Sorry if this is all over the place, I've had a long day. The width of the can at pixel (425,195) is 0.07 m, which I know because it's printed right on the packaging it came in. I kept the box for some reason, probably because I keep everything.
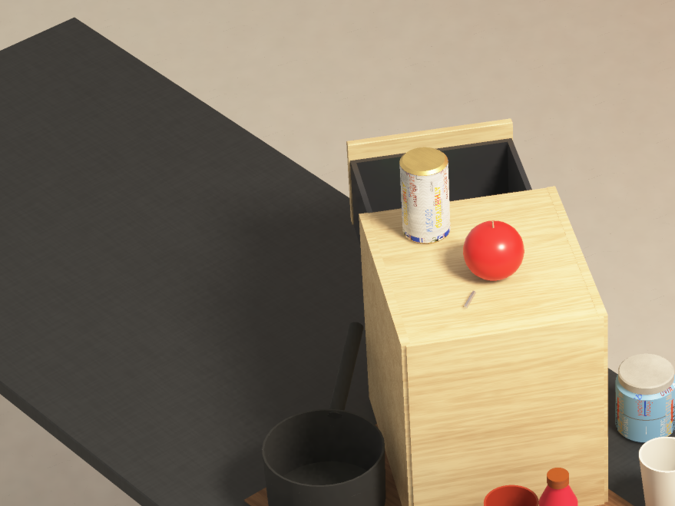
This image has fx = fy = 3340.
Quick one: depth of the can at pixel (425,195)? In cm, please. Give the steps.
Real span ≈ 7.0 cm (as stated)
Edge pixels: (400, 196), (449, 194)
Apparent span = sqrt((449 - 400)^2 + (196 - 194)^2) = 49 px
Depth = focal length * real span / apparent span = 3340 * 7.0 / 49 = 477.1 cm
